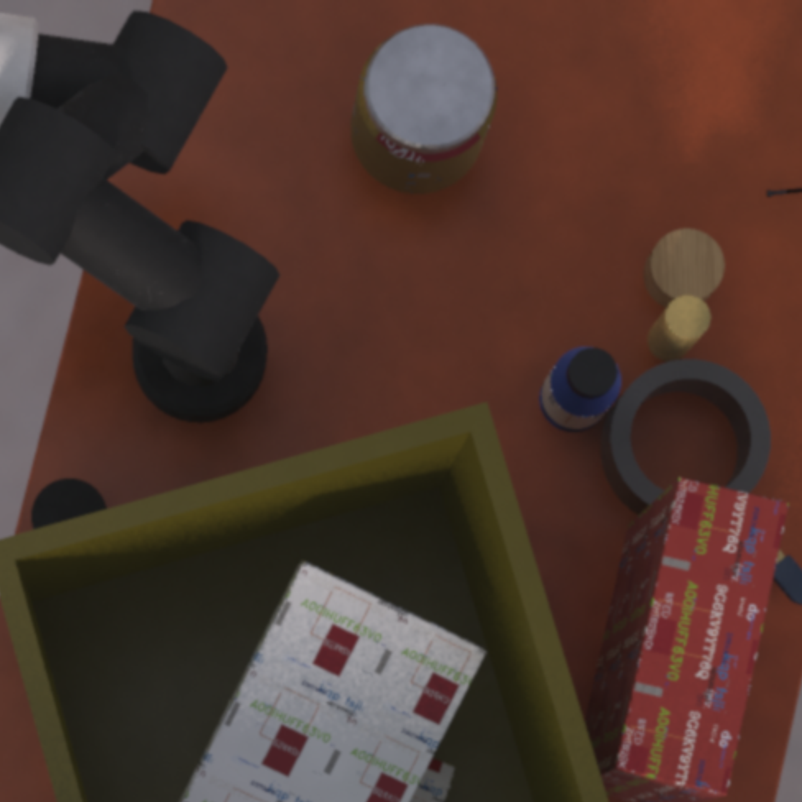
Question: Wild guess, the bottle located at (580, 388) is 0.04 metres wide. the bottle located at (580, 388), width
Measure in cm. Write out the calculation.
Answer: Distance from the camera ≈ 193.2 cm
Edges: (554, 368), (606, 410)
Size in pixels = sqrt((606 - 554)^2 + (410 - 368)^2) = 67 px
Focal length ≈ 3110 px
Physical size = distance from the camera * size in pixels / focal length = 193.2 * 67 / 3110 = 4.2 cm
